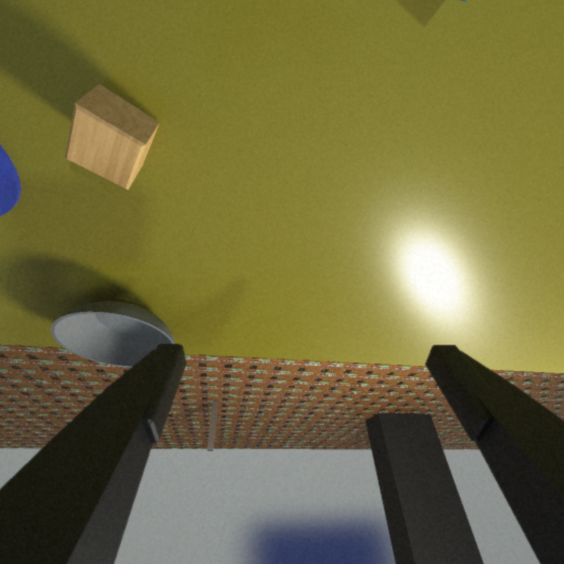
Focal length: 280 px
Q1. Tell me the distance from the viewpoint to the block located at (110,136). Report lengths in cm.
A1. 13.7

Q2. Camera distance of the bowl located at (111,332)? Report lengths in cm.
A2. 32.3

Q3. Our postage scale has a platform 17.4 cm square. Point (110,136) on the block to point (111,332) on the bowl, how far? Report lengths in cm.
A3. 25.5

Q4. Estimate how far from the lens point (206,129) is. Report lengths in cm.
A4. 16.6

